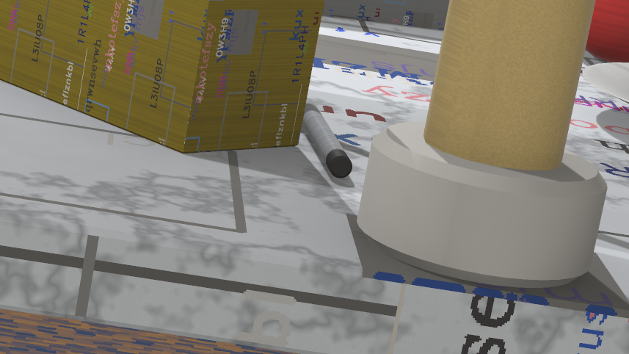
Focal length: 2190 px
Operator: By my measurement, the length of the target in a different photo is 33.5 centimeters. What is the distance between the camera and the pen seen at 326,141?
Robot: 80.9 centimeters.
